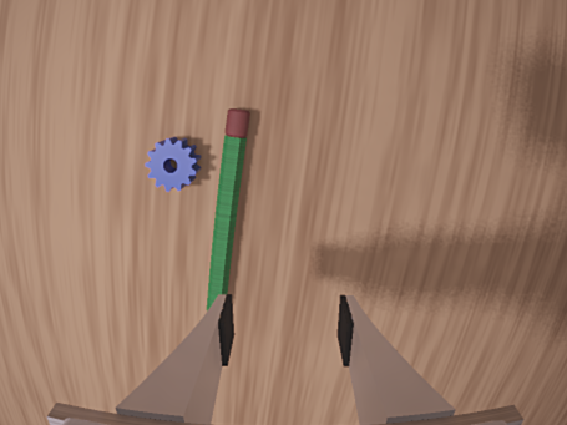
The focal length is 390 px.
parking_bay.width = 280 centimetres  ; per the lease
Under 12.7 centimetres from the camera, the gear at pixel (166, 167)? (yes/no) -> no
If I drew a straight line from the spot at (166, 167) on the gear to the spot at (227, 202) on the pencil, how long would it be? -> about 3.1 centimetres
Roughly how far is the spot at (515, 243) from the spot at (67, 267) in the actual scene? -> about 24.3 centimetres
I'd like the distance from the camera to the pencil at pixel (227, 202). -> about 16.7 centimetres
